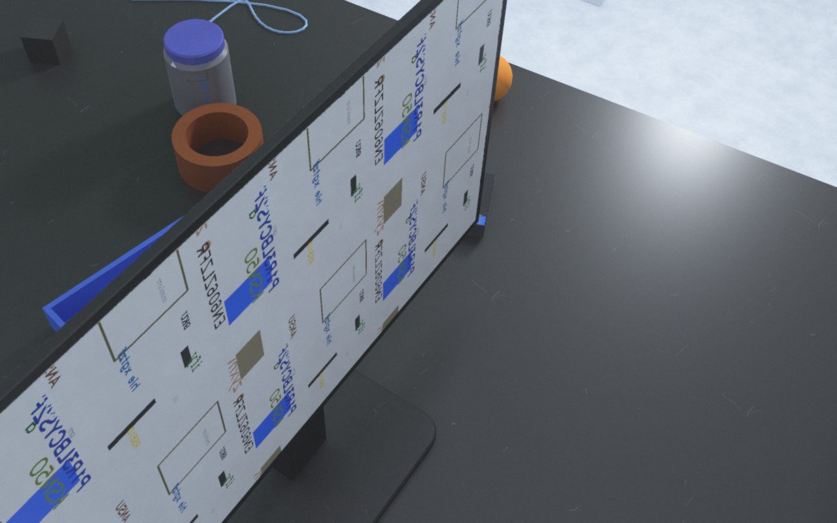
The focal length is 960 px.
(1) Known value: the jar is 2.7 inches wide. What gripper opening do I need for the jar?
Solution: 2.7 inches.
